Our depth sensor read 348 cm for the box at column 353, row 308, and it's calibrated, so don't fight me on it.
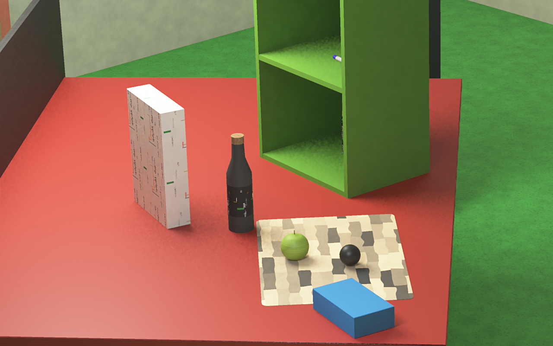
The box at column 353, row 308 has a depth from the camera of 348 cm.
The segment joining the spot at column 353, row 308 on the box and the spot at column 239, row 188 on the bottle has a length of 50 cm.
